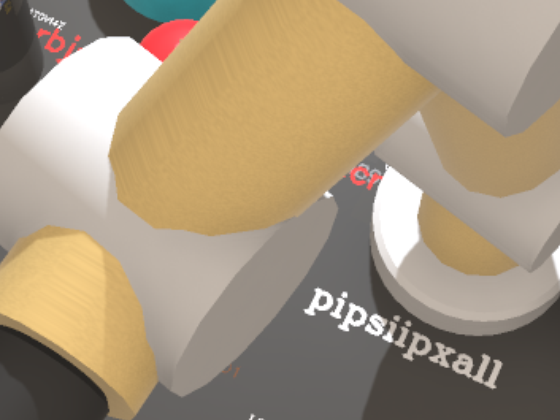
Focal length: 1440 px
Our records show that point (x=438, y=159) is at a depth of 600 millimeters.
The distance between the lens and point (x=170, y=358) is 424 millimeters.
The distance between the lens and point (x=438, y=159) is 600 millimeters.
